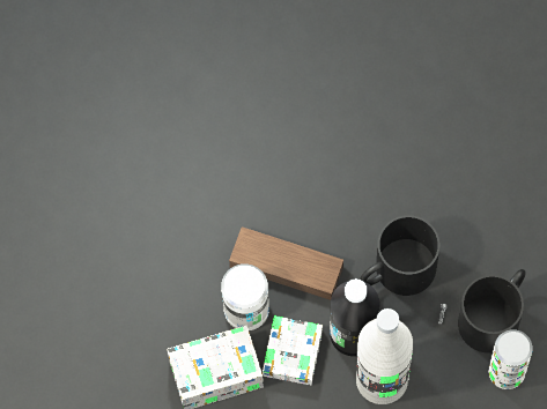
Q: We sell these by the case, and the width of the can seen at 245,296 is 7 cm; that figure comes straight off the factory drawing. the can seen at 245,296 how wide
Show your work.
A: Physical size = 7.0 cm (from the question)
No estimate is needed, so the answer is 7.0 cm.
